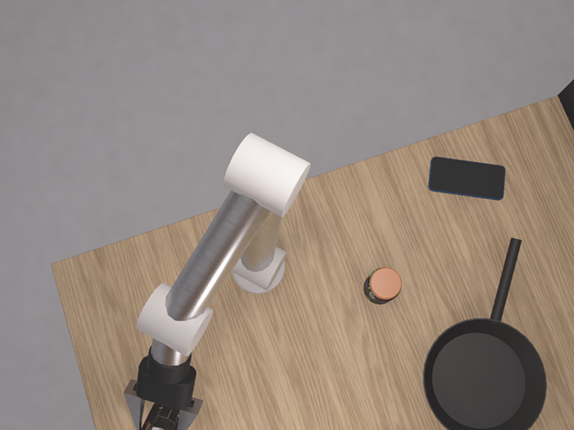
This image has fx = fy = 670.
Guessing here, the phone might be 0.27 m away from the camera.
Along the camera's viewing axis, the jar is 1.28 m out.
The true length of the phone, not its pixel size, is 0.16 m.
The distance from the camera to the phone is 1.42 m.
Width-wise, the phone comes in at 0.07 m.
